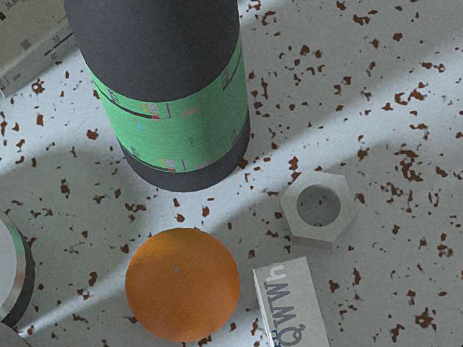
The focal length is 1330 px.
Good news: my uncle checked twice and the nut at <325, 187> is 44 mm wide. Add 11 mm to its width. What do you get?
That comes to 55 mm.
